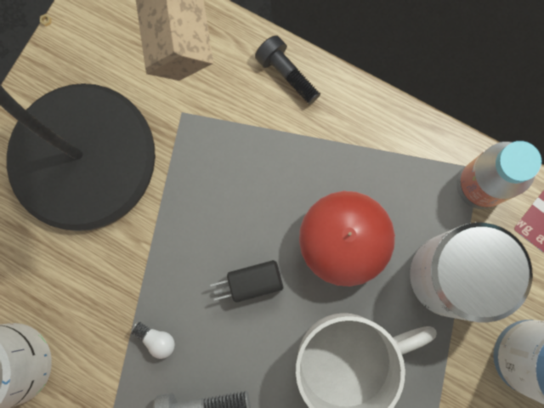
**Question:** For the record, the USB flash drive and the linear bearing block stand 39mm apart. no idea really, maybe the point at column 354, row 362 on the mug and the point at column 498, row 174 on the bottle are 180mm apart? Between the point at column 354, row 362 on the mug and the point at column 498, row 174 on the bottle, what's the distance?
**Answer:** Roughly 207mm

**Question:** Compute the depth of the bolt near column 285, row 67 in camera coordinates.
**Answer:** Roughly 591mm

